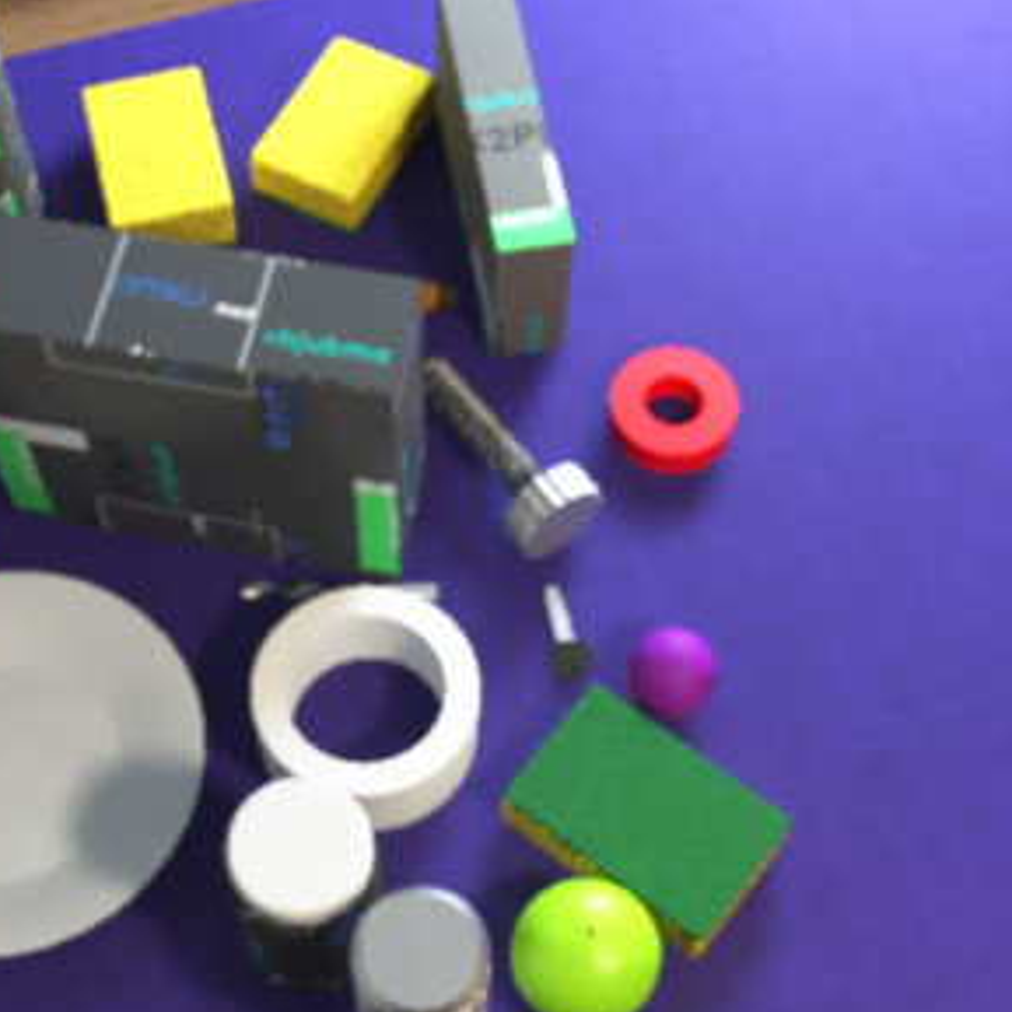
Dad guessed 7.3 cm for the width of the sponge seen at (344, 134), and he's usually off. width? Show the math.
Distance: about 99.0 cm
Edges: (293, 99), (397, 171)
Size in the image = sqrt((397 - 293)^2 + (171 - 99)^2) = 126 px
Focal length: about 1780 px
Physical size = distance * size in the image / focal length = 99.0 * 126 / 1780 = 7.0 cm
